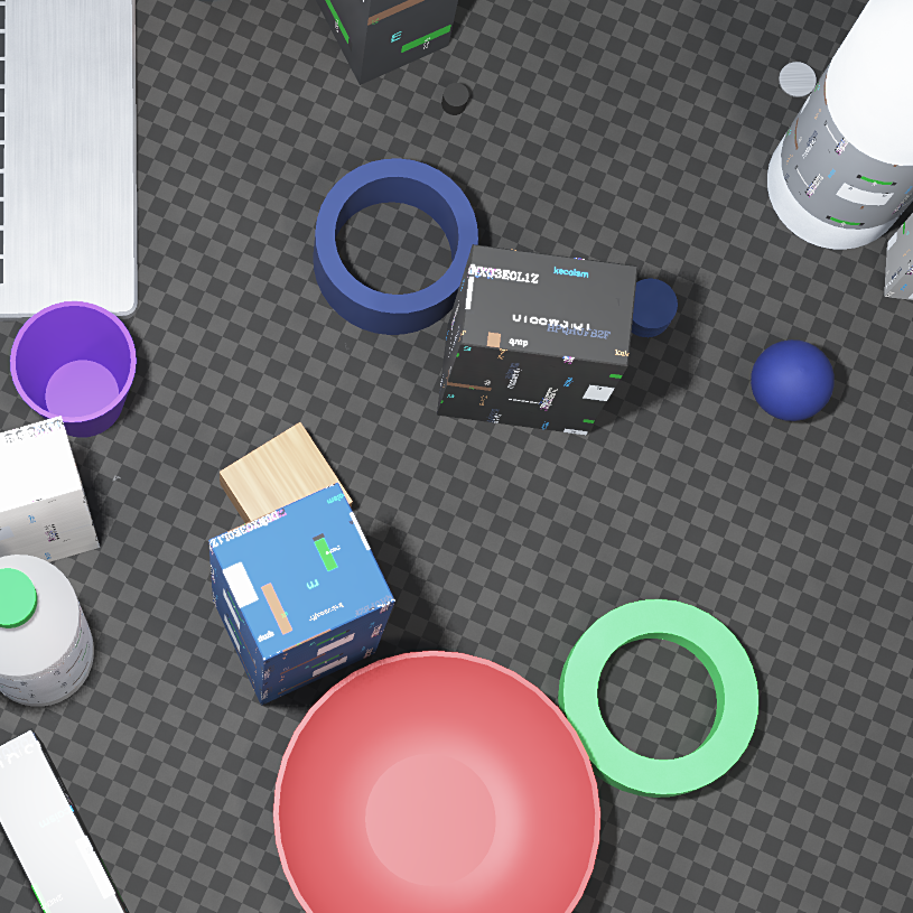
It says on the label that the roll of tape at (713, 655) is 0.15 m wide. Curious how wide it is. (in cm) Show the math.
Physical span = 15.0 cm (your figure)
There's nothing to calculate: the width is 15.0 cm.
